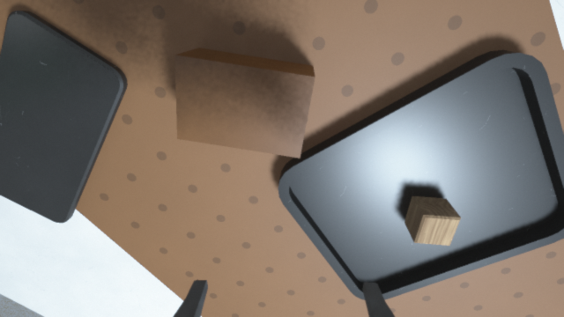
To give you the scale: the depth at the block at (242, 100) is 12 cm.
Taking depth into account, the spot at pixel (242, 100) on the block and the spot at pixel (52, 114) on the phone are 11 cm apart.
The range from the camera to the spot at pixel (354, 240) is 18 cm.
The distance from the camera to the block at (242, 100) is 12 cm.
